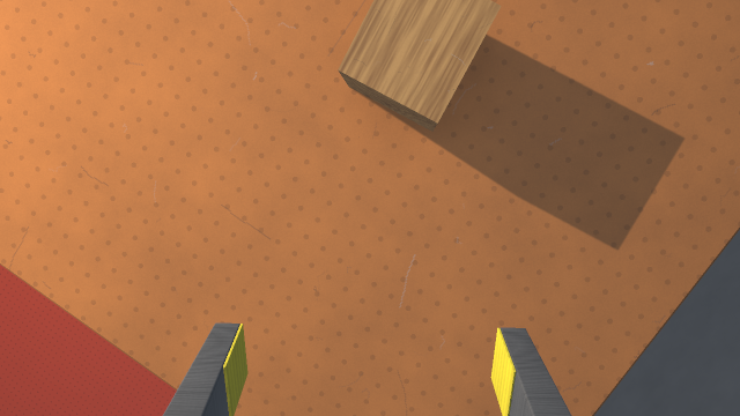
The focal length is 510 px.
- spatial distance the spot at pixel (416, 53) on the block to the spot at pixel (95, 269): 21.6 cm
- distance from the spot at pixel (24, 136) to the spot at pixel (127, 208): 7.2 cm
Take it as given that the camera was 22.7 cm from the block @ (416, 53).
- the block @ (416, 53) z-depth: 22.7 cm
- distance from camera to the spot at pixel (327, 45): 27.4 cm
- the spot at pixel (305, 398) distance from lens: 28.8 cm
